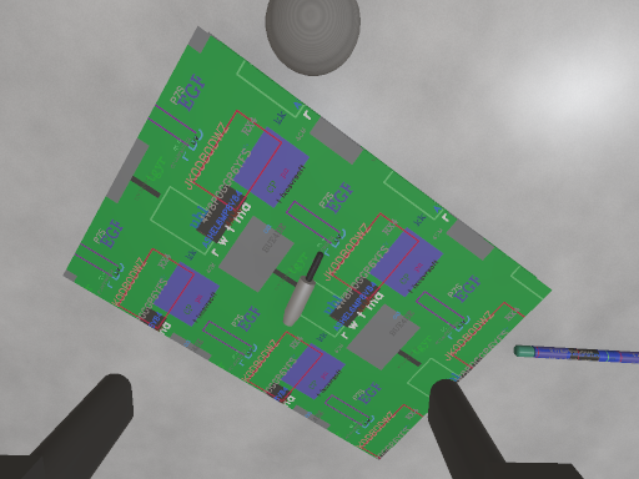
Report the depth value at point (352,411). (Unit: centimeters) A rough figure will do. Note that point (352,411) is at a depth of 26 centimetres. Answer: Depth: 26 centimetres.
